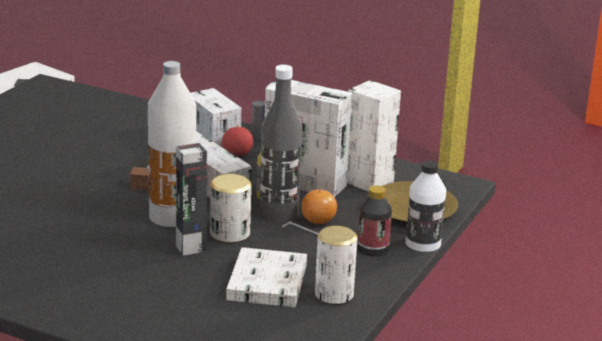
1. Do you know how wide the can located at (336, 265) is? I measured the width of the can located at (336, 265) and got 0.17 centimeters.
0.17 centimeters can't be right. It looks like about 6 centimeters.
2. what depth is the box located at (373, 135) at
Close to 255 centimeters.
